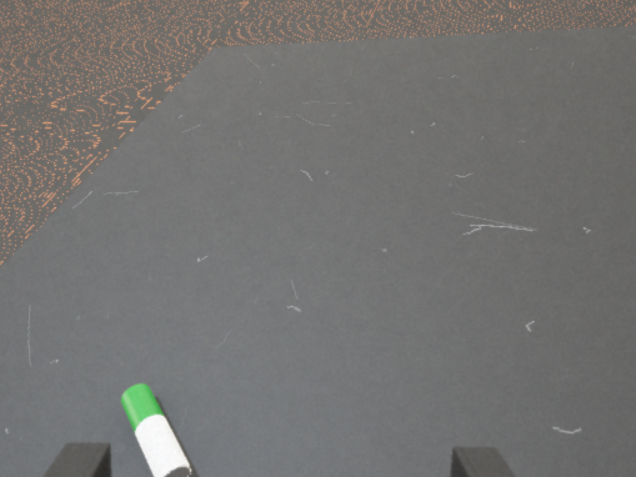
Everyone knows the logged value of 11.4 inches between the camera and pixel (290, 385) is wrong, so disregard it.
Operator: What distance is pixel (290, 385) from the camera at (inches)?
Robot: 9.8 inches
